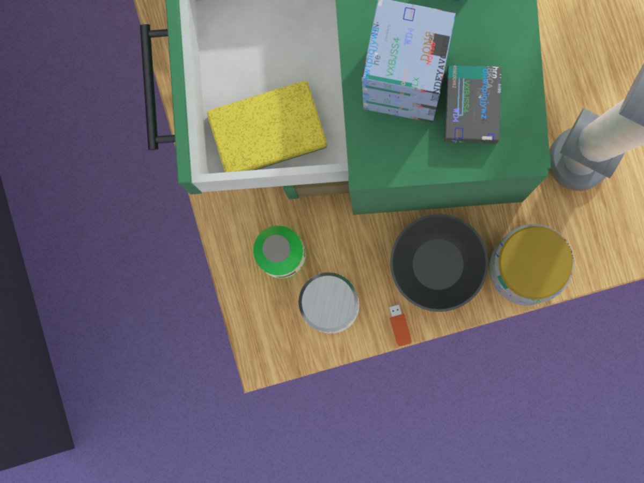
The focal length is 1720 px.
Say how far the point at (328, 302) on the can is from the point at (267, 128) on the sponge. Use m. 0.21m
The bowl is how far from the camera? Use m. It's roughly 2.01m from the lens.
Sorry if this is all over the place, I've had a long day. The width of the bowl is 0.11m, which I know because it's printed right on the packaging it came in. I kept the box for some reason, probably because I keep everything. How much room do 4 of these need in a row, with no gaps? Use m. It works out to 0.44m.
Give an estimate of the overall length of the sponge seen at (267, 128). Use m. 0.11m.
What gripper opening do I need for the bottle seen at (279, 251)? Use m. 0.06m wide.
